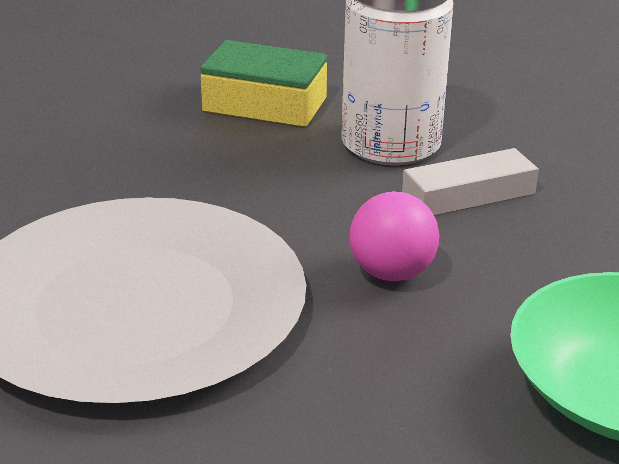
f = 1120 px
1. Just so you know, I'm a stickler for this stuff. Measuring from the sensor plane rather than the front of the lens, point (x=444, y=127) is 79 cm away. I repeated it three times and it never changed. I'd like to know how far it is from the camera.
79 cm
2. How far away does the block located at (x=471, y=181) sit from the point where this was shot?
Approximately 68.9 cm
